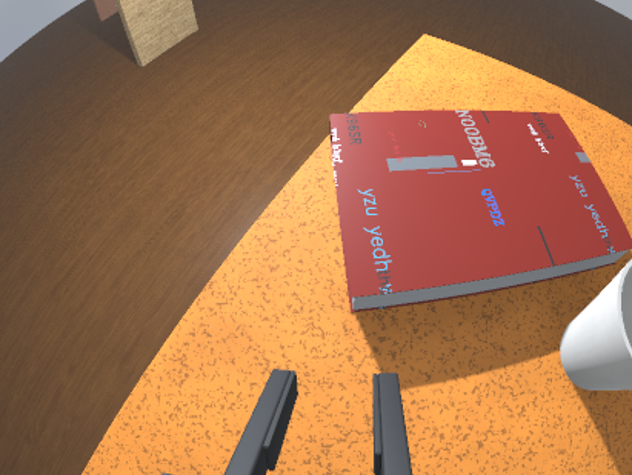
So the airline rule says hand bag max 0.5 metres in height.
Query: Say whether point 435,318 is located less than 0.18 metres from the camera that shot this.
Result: no
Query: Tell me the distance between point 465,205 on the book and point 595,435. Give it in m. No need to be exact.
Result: 0.21 metres
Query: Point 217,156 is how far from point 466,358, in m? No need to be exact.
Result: 1.21 metres
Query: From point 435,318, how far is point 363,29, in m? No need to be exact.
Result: 1.93 metres
